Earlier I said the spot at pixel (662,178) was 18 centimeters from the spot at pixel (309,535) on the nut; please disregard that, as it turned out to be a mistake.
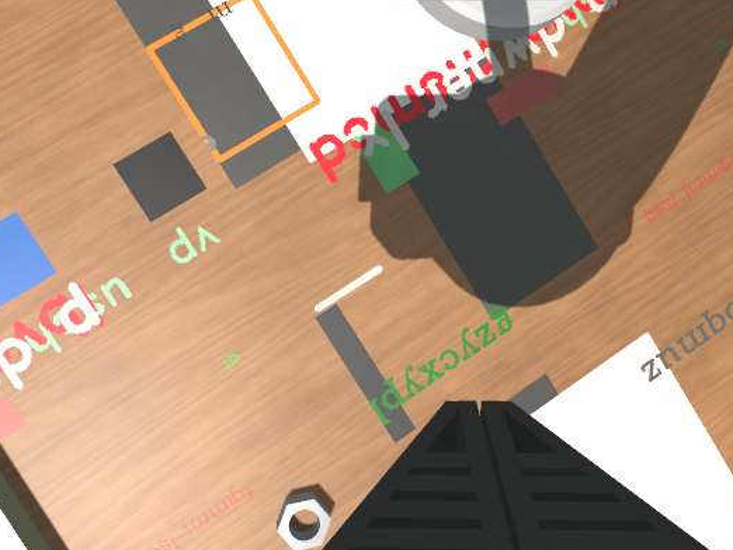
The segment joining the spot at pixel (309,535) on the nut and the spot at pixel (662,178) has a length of 22.2 centimeters.
